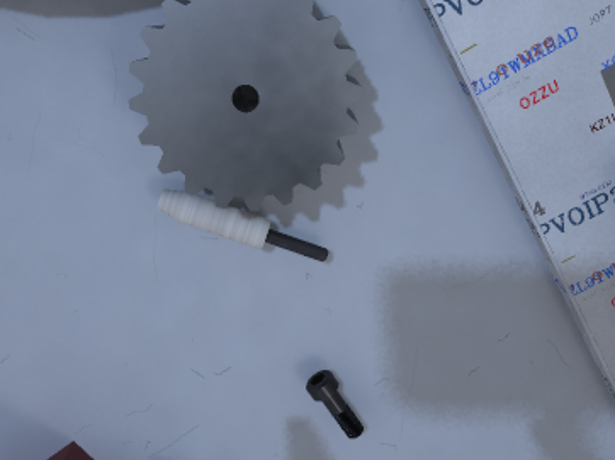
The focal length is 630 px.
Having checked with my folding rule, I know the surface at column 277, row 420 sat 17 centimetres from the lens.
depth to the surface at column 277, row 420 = 17 centimetres
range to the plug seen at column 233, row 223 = 14 centimetres
